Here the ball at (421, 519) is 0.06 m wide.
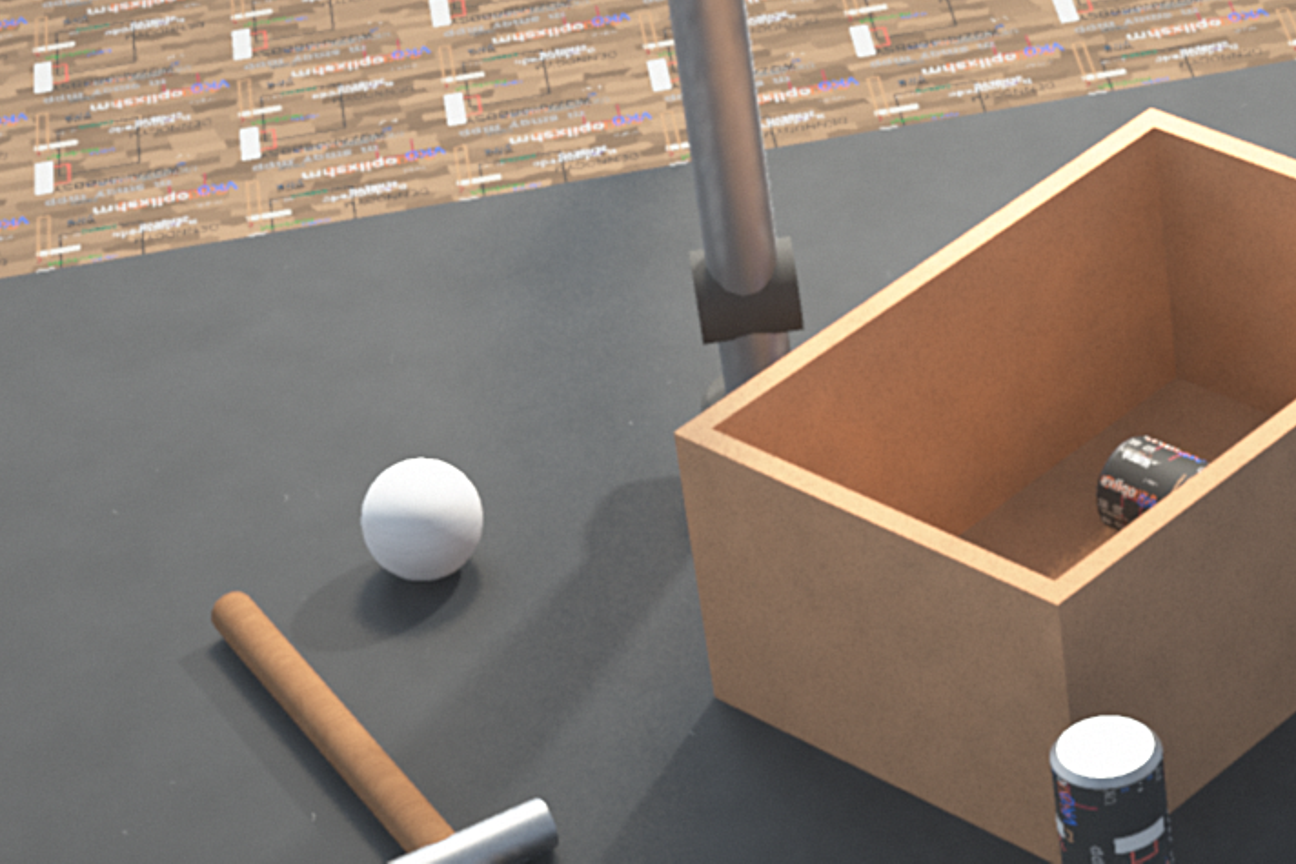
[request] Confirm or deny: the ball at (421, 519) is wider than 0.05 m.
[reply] yes
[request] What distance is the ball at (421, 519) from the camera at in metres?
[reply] 2.53
